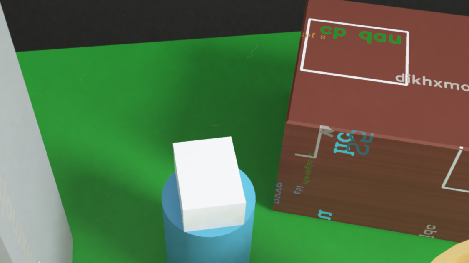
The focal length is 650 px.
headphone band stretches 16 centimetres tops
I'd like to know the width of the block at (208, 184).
2 centimetres
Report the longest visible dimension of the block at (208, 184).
2.9 centimetres
